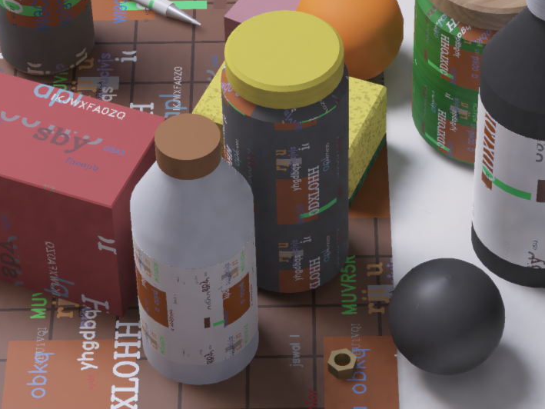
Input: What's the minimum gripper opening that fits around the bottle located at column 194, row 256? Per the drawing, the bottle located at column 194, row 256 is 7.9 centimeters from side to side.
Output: 7.9 centimeters
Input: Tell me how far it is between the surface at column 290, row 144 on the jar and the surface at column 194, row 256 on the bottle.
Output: 10.1 centimeters
